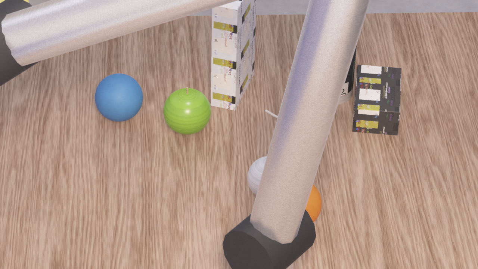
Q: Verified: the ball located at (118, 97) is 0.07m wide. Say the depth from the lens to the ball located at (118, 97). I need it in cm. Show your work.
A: Actual size = 7.0 cm (as stated)
Opposite edges: (95, 97), (142, 97)
Size in pixels = 142 - 95 = 47 px
Focal length ≈ 1460 px
Distance = focal length * actual size / size in pixels = 1460 * 7.0 / 47 = 217.4 cm
